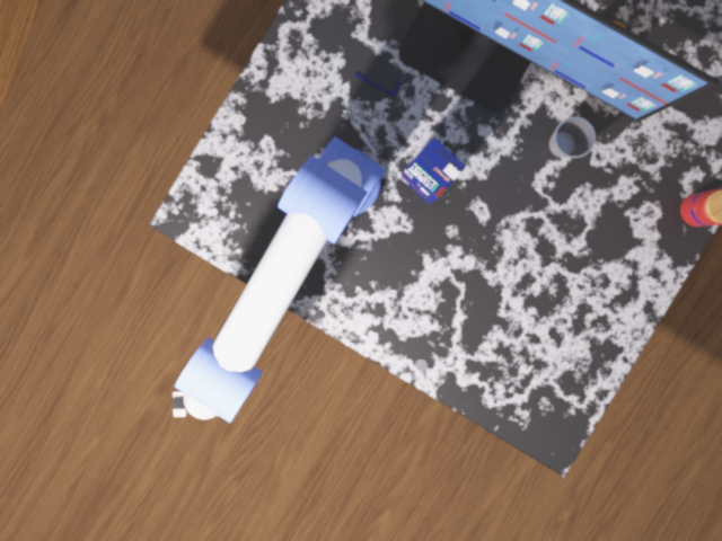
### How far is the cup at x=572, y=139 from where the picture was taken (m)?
Approximately 1.9 m.

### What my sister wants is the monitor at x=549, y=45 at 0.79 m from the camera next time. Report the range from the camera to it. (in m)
1.61 m, roughly.

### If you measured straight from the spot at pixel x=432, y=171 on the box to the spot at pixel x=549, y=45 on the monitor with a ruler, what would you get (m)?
It comes to 0.27 m.

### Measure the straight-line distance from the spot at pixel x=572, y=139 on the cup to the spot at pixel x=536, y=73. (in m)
I'd say 0.13 m.

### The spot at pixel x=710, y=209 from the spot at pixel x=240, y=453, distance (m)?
About 1.36 m, straight-line.

